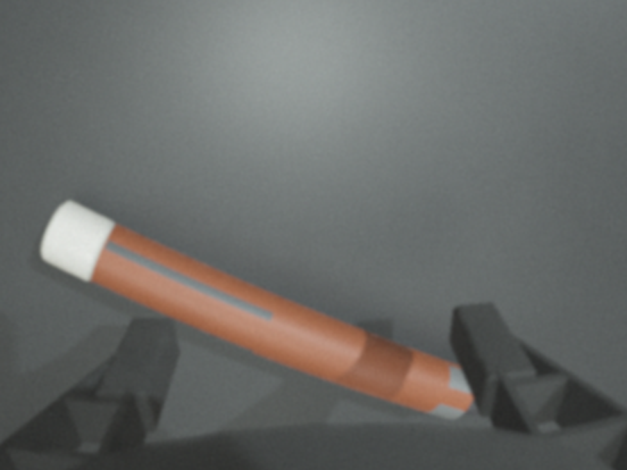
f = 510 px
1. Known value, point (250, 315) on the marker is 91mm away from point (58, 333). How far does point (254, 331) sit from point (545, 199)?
116mm.
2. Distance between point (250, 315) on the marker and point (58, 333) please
91mm.
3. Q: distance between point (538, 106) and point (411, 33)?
53mm.
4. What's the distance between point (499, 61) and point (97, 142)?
139mm.
